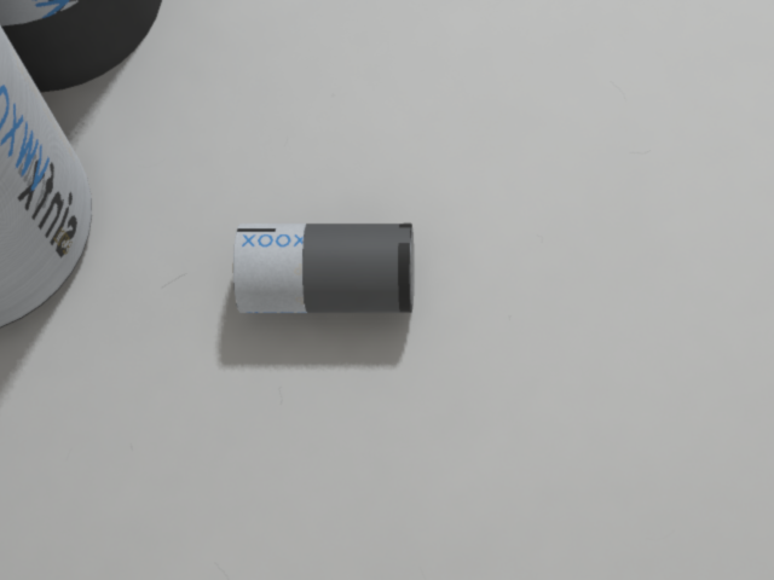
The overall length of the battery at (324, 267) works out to 0.05 meters.
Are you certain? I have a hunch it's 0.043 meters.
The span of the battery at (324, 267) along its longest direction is 0.05 meters.
